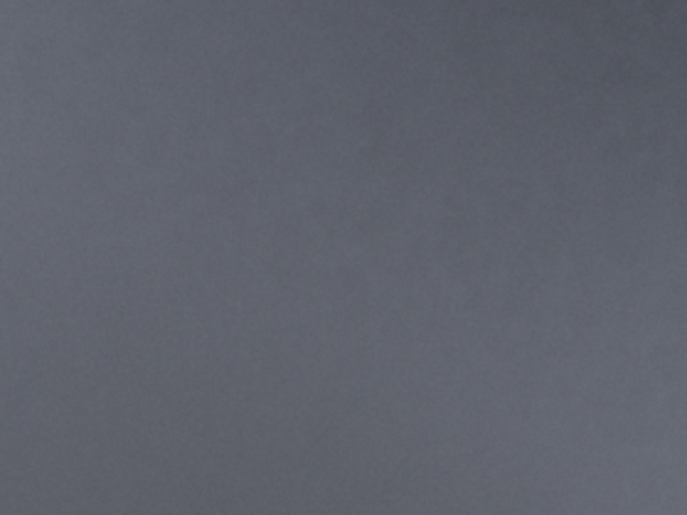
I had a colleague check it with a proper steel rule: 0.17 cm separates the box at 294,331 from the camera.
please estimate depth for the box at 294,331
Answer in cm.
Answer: It looks closer to 7.6 cm, so I'd double-check that 0.17 cm.
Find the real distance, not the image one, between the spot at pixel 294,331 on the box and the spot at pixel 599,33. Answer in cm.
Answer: 1.6 cm
